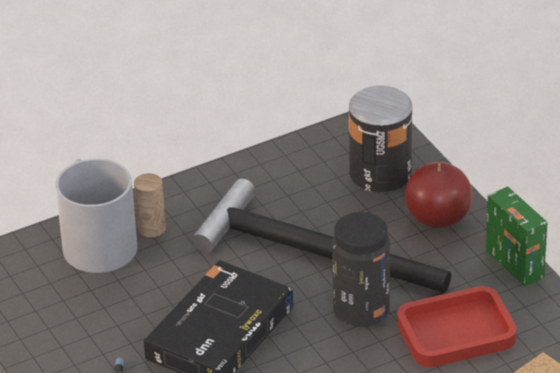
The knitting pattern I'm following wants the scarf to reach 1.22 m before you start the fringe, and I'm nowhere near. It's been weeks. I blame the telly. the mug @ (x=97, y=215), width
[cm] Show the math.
Depth ≈ 288.4 cm
Opposite edges: (60, 218), (134, 211)
Apparent size = √((134 − 60)² + (218 − 211)²) = 74 px
Focal length ≈ 2570 px
True size = depth × apparent size / focal length = 288.4 × 74 / 2570 = 8.3 cm
